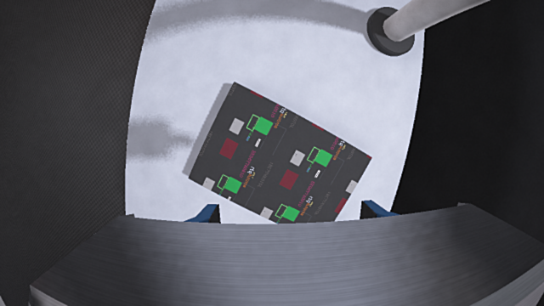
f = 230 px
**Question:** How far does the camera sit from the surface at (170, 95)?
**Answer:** 35.5 centimeters.

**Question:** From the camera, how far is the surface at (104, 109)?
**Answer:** 101.6 centimeters.

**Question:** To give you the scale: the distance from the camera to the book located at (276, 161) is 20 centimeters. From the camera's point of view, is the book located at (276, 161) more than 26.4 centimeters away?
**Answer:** No.

